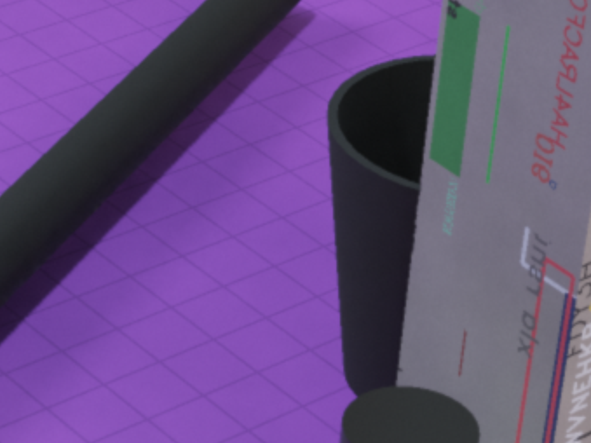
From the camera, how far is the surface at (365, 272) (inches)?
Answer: 31.4in
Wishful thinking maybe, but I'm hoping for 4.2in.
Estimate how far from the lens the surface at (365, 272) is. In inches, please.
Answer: 31.4in
